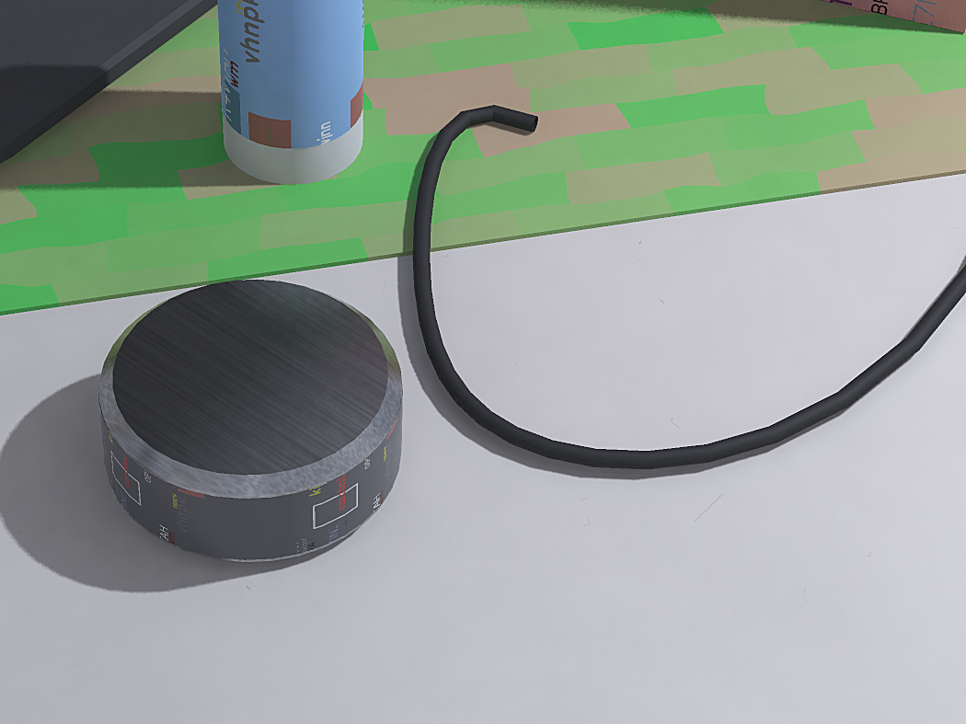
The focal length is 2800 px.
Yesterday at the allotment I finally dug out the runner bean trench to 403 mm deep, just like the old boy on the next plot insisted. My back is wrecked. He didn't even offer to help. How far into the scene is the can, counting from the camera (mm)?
767 mm
